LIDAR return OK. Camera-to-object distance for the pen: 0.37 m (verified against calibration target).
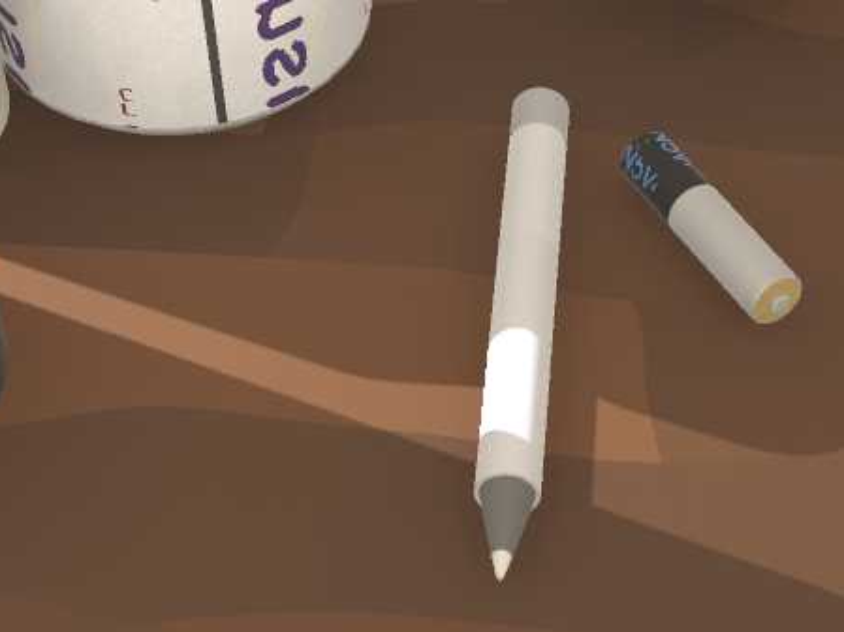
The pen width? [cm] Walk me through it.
Distance from the camera ≈ 37.0 cm, as given
Edges: (491, 331), (551, 336)
Size in pixels = √((551 - 491)² + (336 - 331)²) = 60 px
Focal length ≈ 2220 px
True size = distance from the camera · size in pixels / focal length = 37.0 · 60 / 2220 = 1.0 cm
